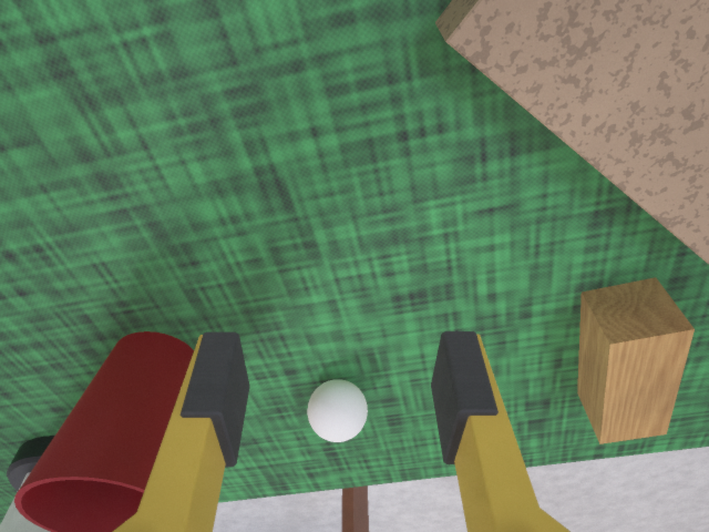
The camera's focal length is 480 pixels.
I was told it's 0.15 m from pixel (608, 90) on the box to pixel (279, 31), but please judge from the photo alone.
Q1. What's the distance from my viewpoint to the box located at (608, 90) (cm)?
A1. 18 centimetres

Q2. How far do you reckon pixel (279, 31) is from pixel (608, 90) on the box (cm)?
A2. 12.9 centimetres

